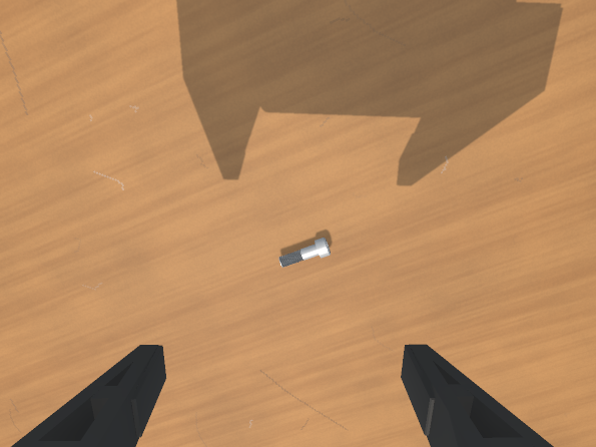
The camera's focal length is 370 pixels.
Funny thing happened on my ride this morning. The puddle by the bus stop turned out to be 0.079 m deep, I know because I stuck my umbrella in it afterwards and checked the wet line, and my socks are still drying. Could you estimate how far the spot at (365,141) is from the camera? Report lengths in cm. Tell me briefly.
Around 14.2cm.
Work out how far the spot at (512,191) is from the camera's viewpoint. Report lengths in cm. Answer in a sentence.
It's roughly 14.8cm from the lens.
